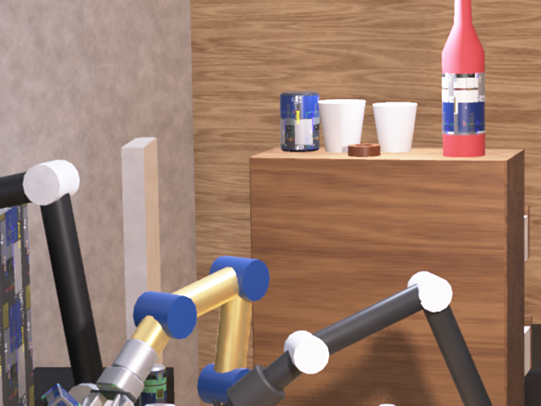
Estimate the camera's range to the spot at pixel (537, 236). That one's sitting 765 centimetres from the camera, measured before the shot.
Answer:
Measured from the camera, the spot at pixel (537, 236) is 765 centimetres away.
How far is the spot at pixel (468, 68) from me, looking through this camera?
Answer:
The distance from the camera to the spot at pixel (468, 68) is 418 centimetres.
